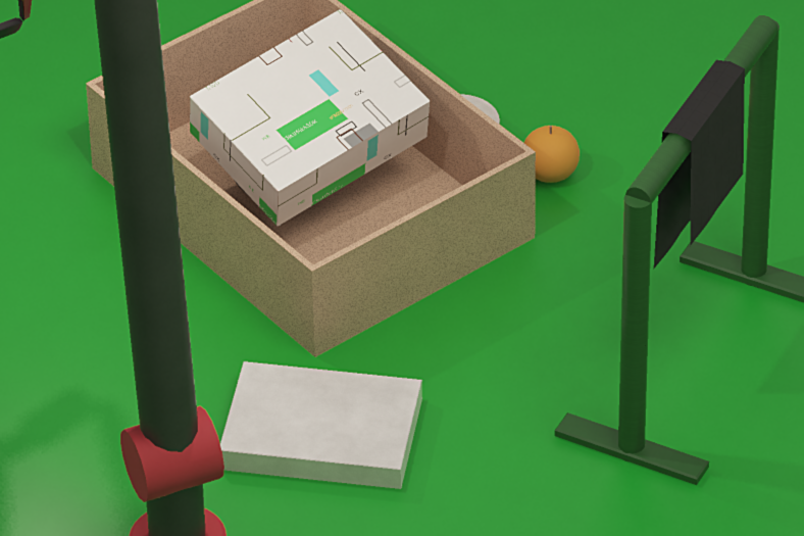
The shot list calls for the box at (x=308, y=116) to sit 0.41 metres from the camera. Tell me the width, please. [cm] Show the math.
Distance from the camera ~ 478.3 cm
Edge pixels: (224, 167), (394, 65)
Apparent size = sqrt((394 - 224)**2 + (167 - 65)**2) = 198 px
Focal length ~ 4460 px
True size = distance from the camera * apparent size / focal length = 478.3 * 198 / 4460 = 21.2 cm
